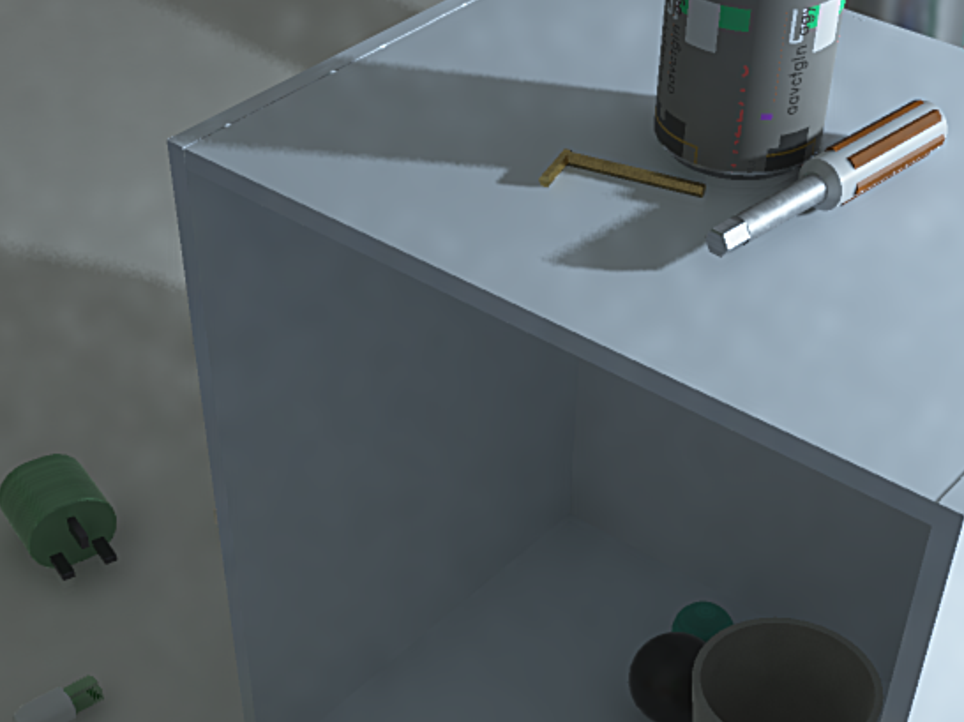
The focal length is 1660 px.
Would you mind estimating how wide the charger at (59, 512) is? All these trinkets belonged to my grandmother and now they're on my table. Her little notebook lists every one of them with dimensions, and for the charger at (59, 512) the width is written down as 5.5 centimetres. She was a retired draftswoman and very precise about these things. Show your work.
Actual size ~ 5.5 cm (from the question)
There's nothing to calculate: the width is 5.5 cm.
